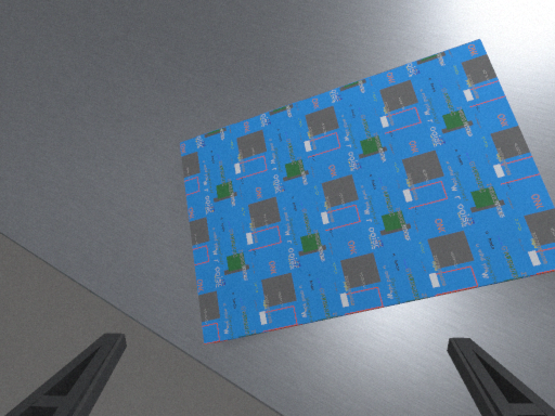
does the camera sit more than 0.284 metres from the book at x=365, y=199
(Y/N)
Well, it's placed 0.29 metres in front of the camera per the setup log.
Y
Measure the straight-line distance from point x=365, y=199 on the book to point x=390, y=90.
A straight line from point x=365, y=199 on the book to point x=390, y=90 would be 0.088 metres long.
